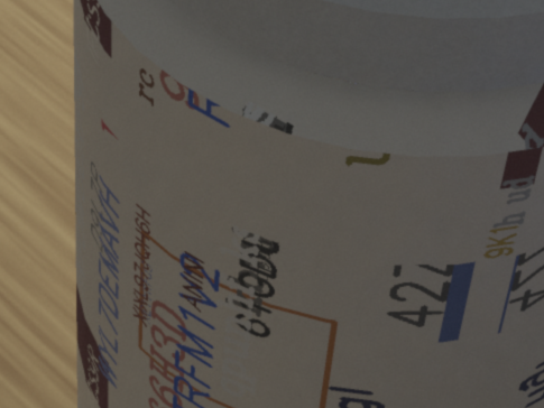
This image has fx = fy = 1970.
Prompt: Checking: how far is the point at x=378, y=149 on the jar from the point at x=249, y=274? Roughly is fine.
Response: 3 centimetres

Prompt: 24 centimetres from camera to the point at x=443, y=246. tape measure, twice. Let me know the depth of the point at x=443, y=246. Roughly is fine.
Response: 24 centimetres

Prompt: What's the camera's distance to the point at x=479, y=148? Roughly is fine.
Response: 23 centimetres

